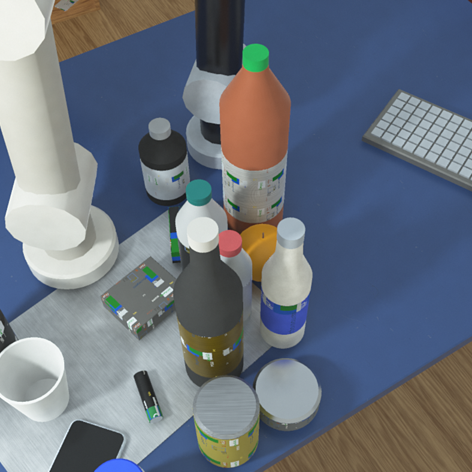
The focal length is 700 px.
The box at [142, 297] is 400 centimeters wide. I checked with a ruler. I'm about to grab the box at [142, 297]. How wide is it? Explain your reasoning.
400 centimeters can't be right, so I'll go by the picture.
Depth ≈ 94.2 cm
Edge pixels: (118, 319), (171, 274)
Size in the image = sqrt((171 - 118)^2 + (319 - 274)^2) = 70 px
Physical size = depth * size in the image / focal length = 94.2 * 70 / 700 = 9.4 cm
